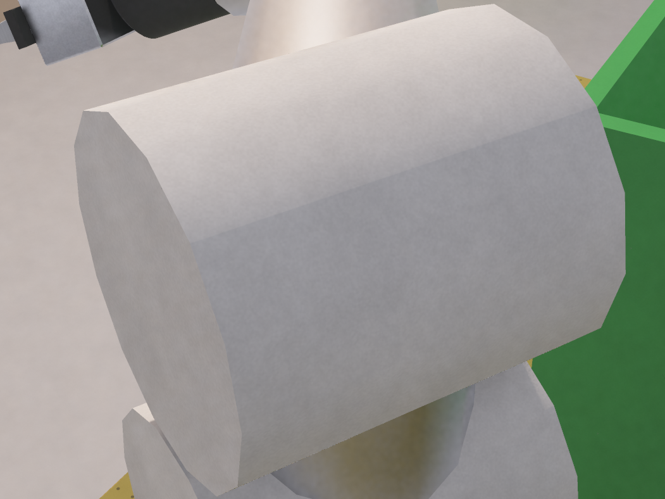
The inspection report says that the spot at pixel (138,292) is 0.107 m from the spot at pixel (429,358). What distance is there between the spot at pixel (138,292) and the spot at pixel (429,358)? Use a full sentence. The direct distance between the spot at pixel (138,292) and the spot at pixel (429,358) works out to 0.107 m.
